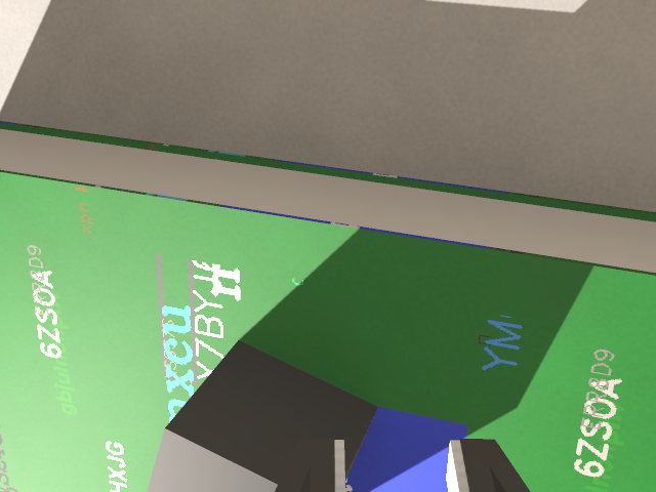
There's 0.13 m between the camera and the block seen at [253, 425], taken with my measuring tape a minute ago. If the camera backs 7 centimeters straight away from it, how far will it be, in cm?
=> 20 centimeters
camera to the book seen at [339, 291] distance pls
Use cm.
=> 13.6 centimeters
